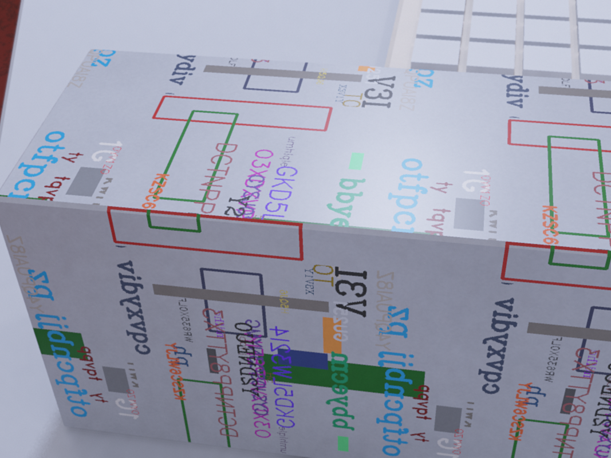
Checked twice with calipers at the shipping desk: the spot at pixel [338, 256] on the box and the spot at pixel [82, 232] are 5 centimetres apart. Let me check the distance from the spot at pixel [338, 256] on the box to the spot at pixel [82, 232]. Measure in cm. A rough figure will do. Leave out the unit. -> 5
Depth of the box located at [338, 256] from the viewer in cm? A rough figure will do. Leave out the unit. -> 18
